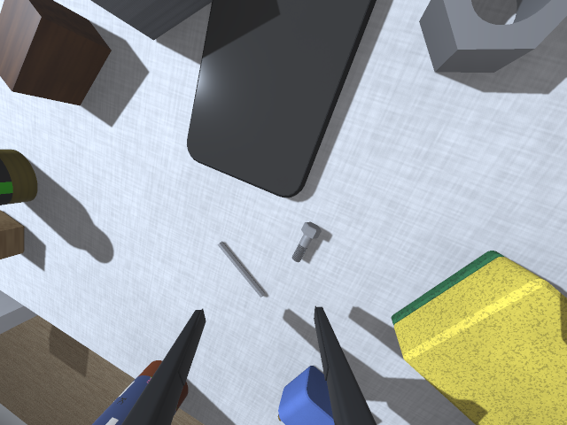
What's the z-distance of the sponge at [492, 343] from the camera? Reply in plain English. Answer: It's about 8.5 cm away.
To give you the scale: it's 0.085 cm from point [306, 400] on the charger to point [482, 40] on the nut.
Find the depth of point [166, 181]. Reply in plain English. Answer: Depth: 14.7 cm.
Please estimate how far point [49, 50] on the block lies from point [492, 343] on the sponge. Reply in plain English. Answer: Just about 26.1 cm.
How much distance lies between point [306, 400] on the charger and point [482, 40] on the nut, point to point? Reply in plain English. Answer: Roughly 19.3 cm. The 0.085 cm figure must have the wrong number or unit.
